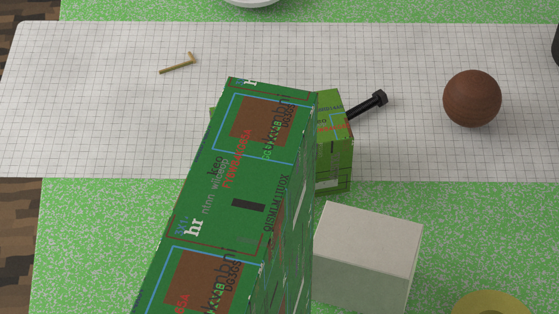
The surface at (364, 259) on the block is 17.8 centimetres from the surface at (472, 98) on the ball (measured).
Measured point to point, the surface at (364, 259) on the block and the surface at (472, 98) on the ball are 17.8 centimetres apart.
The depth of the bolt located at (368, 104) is 70.1 centimetres.
